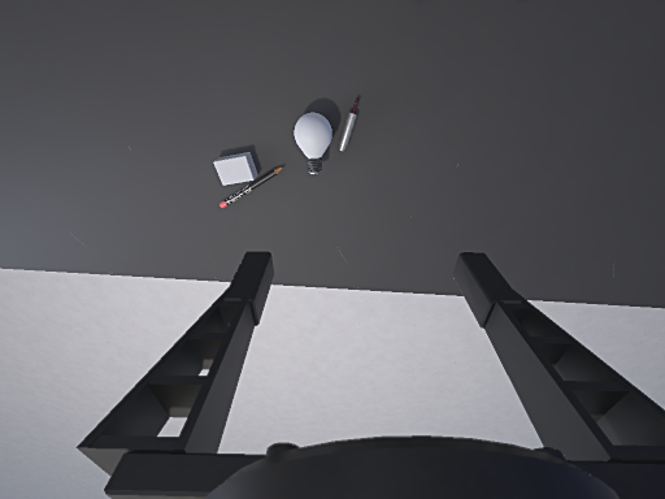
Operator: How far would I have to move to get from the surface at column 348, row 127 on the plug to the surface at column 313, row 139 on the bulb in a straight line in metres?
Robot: Around 0.045 meters
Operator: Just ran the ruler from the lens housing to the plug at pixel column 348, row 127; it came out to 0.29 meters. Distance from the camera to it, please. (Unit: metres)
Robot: 0.29 meters
